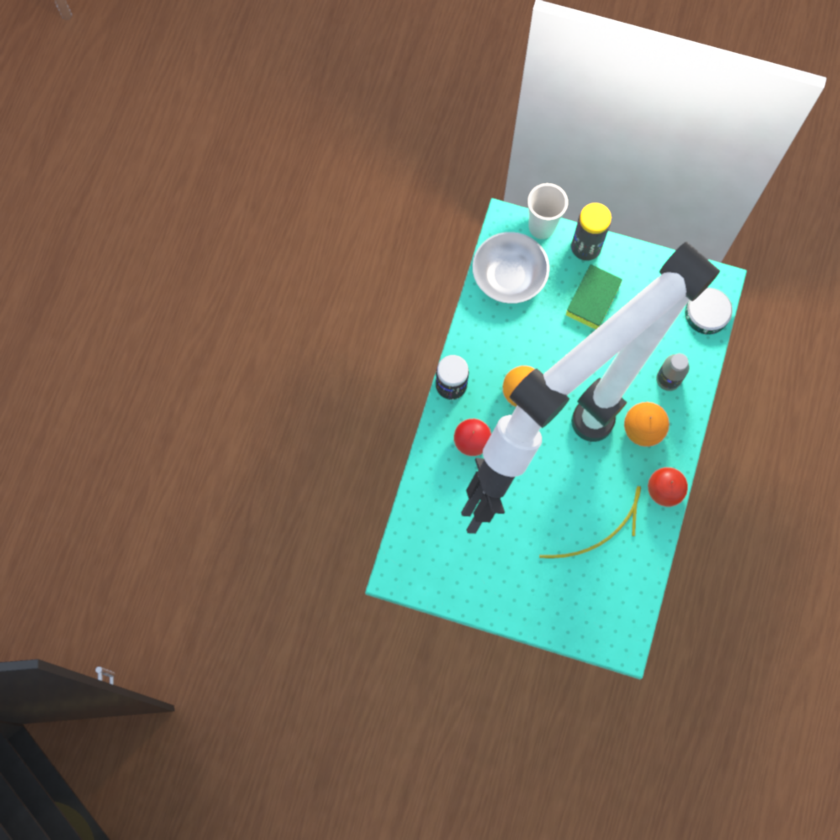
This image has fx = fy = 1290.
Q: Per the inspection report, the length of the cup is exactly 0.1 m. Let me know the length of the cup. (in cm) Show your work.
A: Real span ~ 10.0 cm, as given
Answer: 10.0 cm
